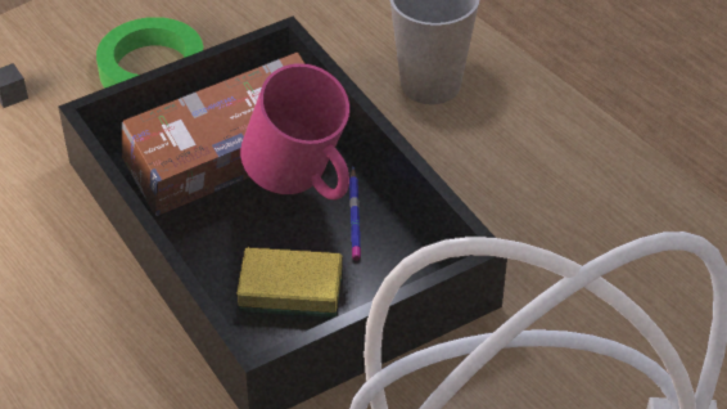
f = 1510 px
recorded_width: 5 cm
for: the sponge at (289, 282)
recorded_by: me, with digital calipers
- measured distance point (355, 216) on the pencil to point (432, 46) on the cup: 16 cm.
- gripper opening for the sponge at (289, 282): 5 cm.
